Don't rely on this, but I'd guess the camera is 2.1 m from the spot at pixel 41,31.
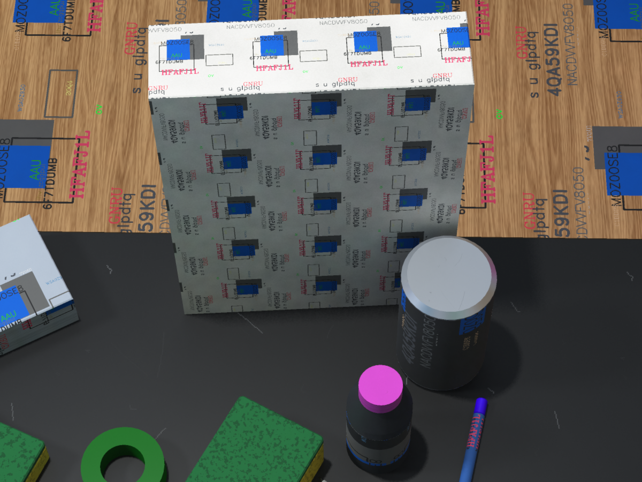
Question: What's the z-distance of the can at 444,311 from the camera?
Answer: Close to 1.175 m.

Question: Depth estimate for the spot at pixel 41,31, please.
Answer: I'd estimate 2.467 m.

